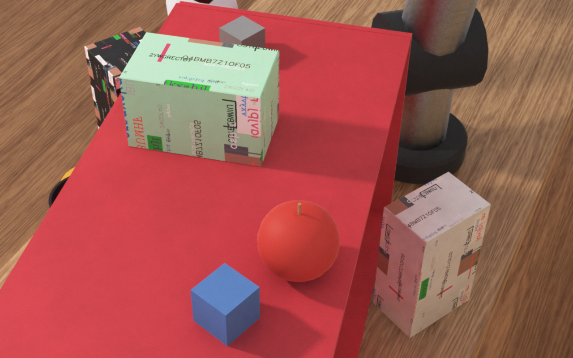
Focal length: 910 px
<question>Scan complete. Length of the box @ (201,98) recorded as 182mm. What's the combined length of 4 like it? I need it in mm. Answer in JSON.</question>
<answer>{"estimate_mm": 728}</answer>
